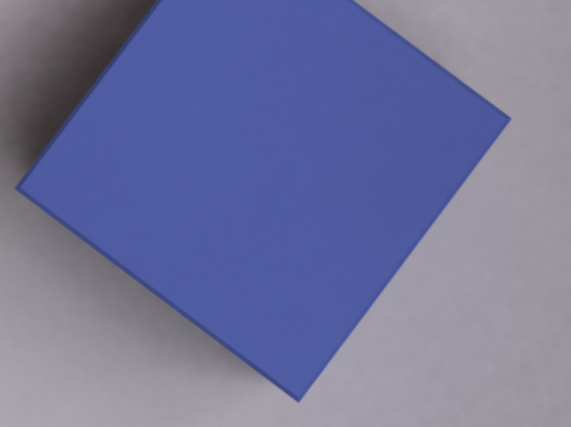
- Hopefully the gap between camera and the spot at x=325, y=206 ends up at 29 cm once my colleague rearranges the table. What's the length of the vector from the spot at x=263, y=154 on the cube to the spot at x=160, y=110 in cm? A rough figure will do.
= 2
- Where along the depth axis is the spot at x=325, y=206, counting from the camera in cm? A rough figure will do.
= 33
